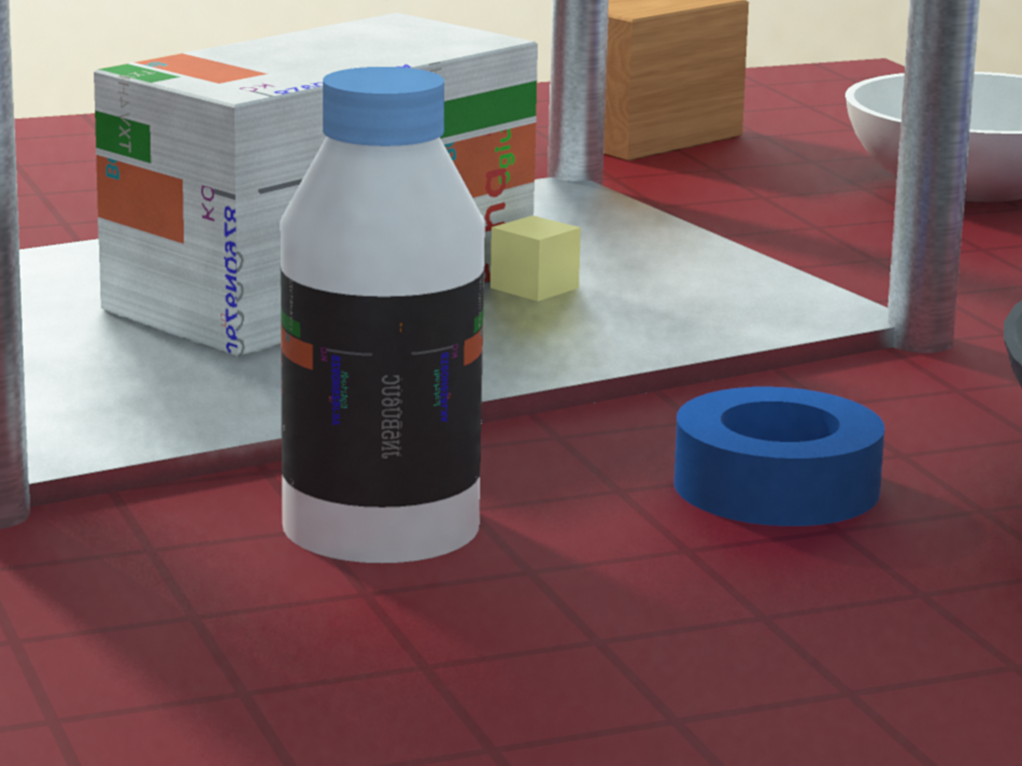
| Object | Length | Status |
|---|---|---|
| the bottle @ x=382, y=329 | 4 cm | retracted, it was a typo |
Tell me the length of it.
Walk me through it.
Depth ~ 65.4 cm
Endpoints: (382, 67), (382, 562)
Size in pixels = 562 - 67 = 495 px
Focal length ~ 2630 px
Real size = depth * size in pixels / focal length = 65.4 * 495 / 2630 = 12.3 cm
